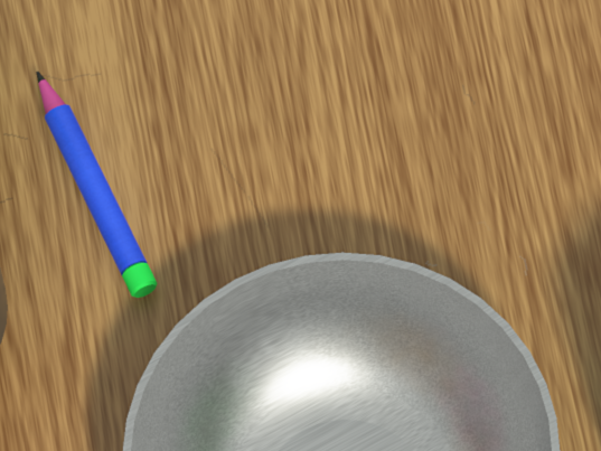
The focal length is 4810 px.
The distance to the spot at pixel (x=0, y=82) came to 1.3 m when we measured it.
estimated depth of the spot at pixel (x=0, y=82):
1.3 m
